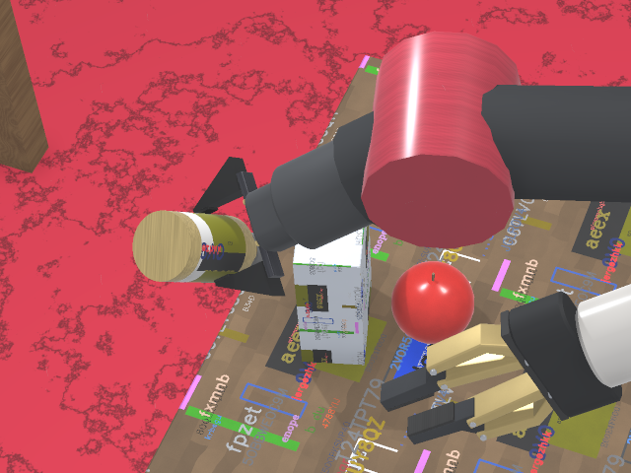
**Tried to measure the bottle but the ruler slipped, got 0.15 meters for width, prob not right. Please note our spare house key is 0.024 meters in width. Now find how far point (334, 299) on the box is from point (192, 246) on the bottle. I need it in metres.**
0.28

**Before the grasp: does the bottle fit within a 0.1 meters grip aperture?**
yep

